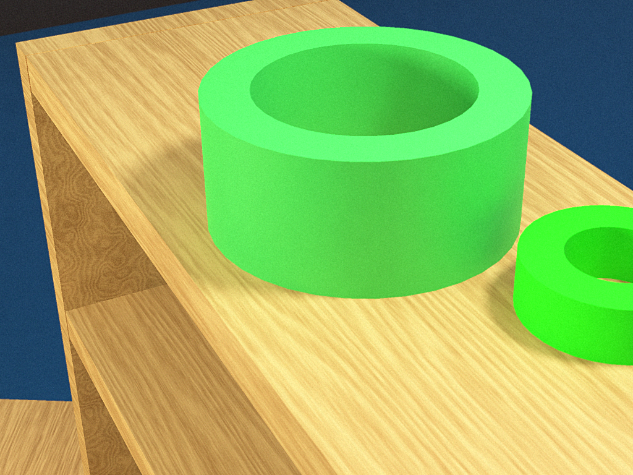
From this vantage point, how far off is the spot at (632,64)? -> I'd say 3130 mm.
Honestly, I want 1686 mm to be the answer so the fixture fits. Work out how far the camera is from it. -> The camera is 3130 mm from the spot at (632,64).
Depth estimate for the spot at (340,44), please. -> It's roughly 416 mm from the lens.
